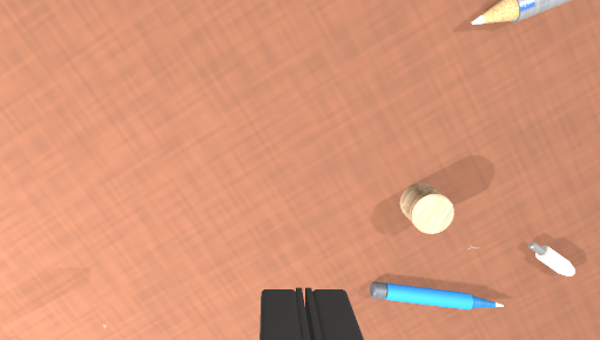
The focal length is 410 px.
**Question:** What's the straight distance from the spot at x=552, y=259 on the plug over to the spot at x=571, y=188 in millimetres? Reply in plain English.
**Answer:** It comes to 50mm.

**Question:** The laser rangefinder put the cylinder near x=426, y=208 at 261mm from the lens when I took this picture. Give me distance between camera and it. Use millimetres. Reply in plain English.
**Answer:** It's 261mm away.

